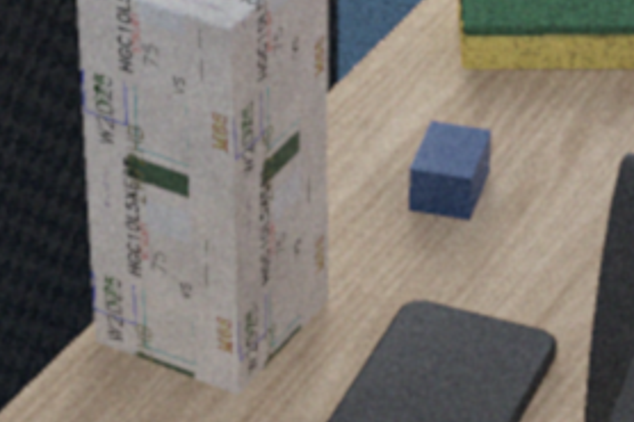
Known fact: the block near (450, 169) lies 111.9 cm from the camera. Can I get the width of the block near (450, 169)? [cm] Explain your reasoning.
Distance from the camera = 111.9 cm, as given
Endpoints: (412, 164), (486, 176)
Span in pixels = sqrt((486 - 412)**2 + (176 - 164)**2) = 75 px
Focal length ~ 2980 px
True span = distance from the camera * span in pixels / focal length = 111.9 * 75 / 2980 = 2.8 cm
